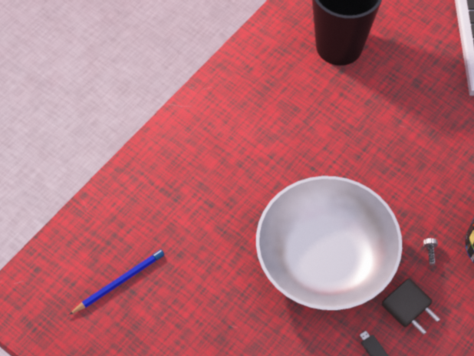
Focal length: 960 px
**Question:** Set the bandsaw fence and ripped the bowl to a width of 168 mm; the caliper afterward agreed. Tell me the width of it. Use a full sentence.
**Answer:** In reality, the bowl is 168 mm wide.

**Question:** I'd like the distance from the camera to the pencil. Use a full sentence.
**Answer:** Measured from the camera, the pencil is 1115 mm away.

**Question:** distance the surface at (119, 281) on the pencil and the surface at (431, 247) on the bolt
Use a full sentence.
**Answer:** The Euclidean distance from the surface at (119, 281) on the pencil to the surface at (431, 247) on the bolt measures 371 mm.

